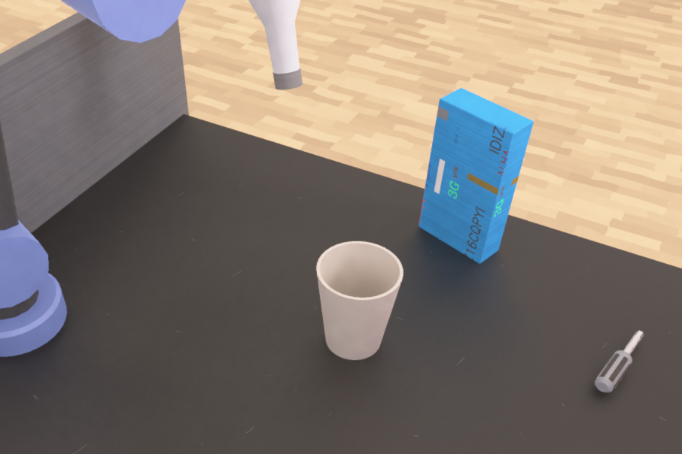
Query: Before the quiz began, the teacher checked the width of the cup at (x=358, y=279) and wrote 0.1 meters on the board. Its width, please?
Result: 0.1 meters
